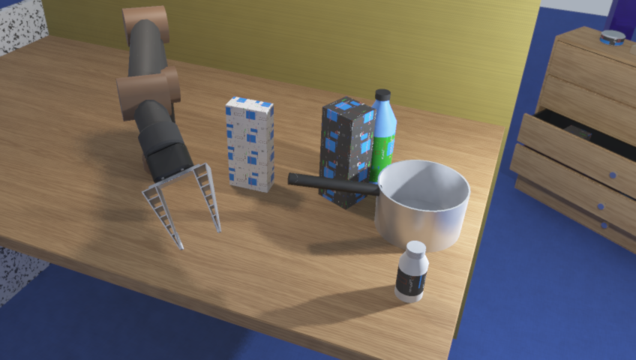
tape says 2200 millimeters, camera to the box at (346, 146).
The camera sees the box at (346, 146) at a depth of 2200 millimeters.
